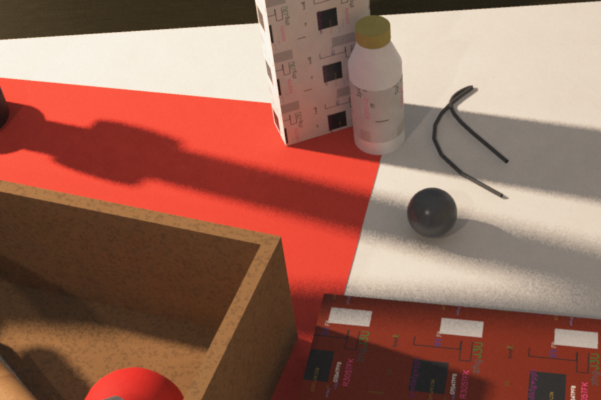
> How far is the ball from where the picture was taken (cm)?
89.5
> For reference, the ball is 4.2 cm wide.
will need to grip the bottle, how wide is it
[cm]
4.6
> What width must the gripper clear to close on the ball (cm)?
4.2
